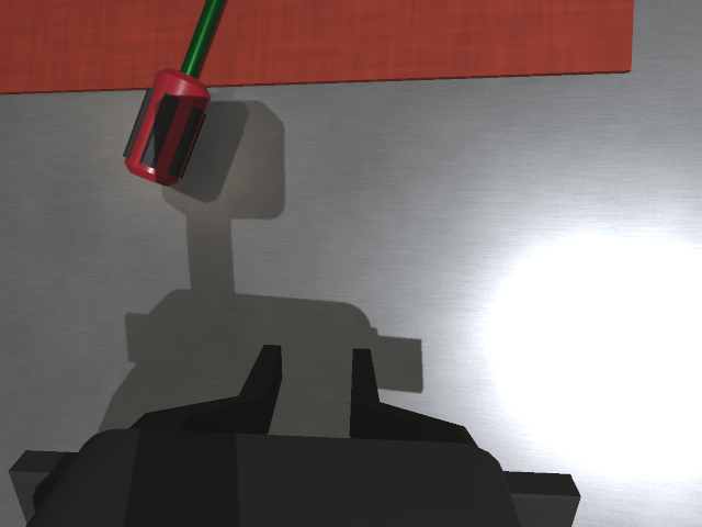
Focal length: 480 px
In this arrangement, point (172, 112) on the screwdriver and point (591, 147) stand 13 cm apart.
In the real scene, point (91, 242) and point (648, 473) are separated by 20.1 cm, point to point.
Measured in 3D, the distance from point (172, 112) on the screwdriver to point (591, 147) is 13 cm.
